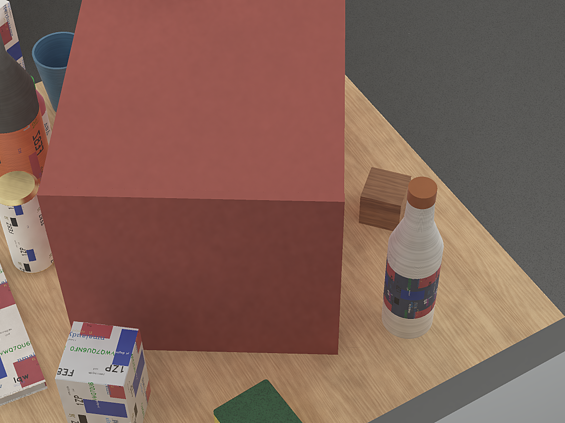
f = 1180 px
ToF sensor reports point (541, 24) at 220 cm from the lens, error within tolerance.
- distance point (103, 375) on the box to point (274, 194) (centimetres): 18.8
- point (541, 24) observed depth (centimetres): 220
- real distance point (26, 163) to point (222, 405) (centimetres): 29.1
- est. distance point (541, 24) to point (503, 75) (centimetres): 16.2
